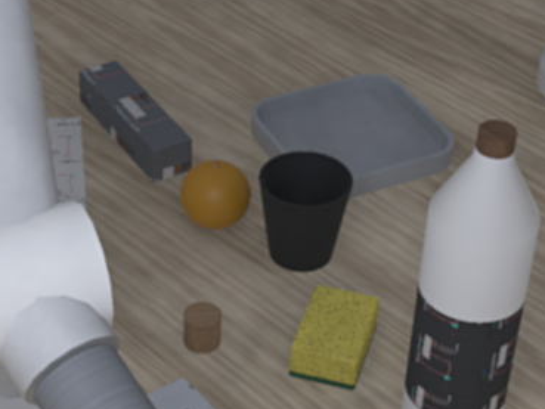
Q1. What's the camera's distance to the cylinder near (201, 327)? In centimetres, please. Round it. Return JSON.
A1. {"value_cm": 144}

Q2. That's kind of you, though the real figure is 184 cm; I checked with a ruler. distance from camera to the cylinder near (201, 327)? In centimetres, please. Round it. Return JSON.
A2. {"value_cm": 184}

